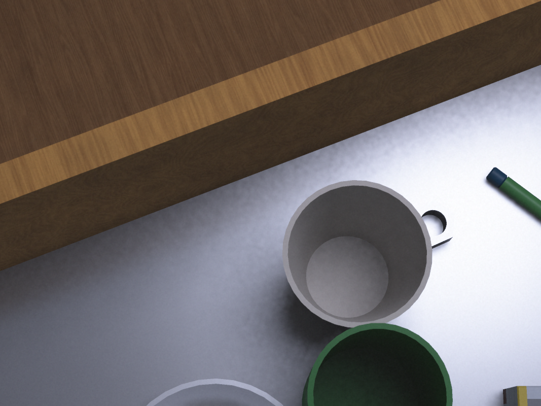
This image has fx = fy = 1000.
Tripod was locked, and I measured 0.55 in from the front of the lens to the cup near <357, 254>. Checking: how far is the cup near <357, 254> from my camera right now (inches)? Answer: That 0.55 in doesn't fit this picture. I'd estimate 24.6 in.
